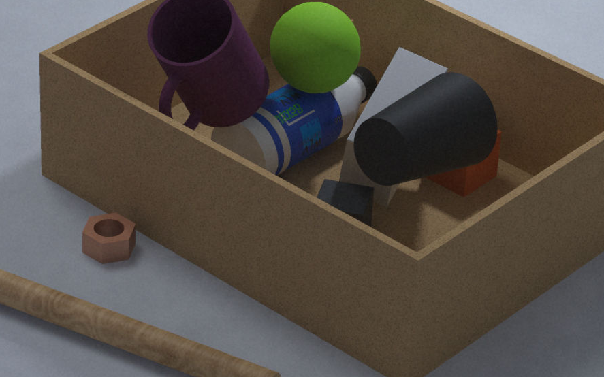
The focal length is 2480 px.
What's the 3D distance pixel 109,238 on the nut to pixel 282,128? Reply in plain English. Between pixel 109,238 on the nut and pixel 282,128, the distance is 0.18 meters.
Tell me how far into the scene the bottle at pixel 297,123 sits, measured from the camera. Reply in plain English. The distance between the lens and the bottle at pixel 297,123 is 2.07 meters.
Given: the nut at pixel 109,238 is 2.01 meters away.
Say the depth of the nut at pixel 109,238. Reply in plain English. The depth of the nut at pixel 109,238 is 2.01 meters.
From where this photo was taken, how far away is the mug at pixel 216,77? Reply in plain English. The camera is separated from the mug at pixel 216,77 by 2.01 meters.
